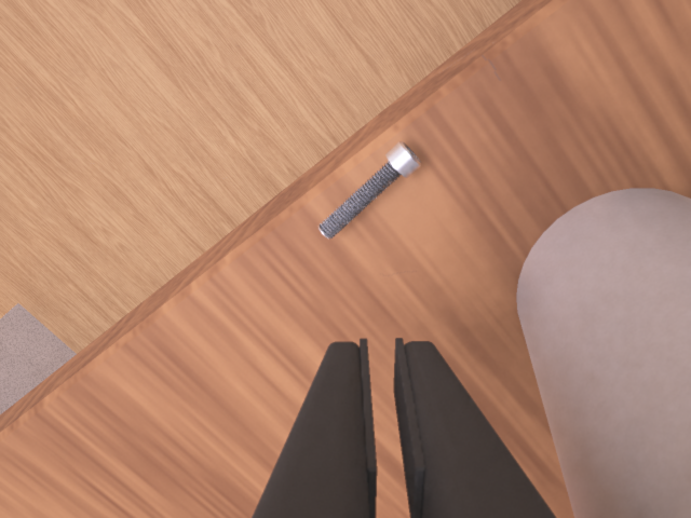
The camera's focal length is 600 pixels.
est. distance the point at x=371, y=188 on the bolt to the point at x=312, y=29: 93.4 centimeters.
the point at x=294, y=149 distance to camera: 108.2 centimeters.
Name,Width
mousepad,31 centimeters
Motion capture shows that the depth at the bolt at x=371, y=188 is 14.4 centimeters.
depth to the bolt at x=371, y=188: 14.4 centimeters.
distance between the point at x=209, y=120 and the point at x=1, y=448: 94.2 centimeters.
